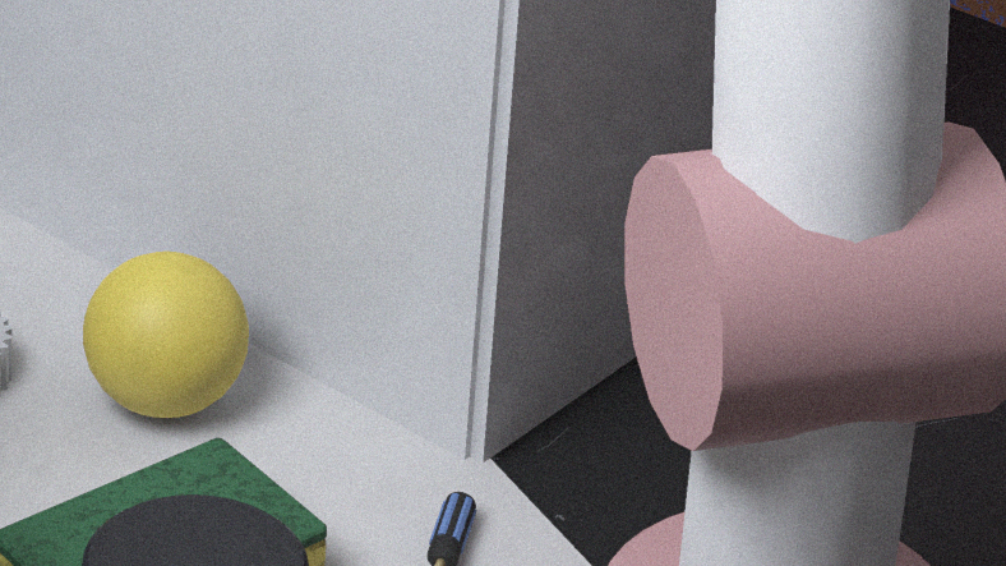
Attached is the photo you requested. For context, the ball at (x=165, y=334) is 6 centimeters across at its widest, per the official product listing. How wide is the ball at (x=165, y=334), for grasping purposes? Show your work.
Real span ≈ 6.0 cm (from the question)
Answer: 6.0 cm
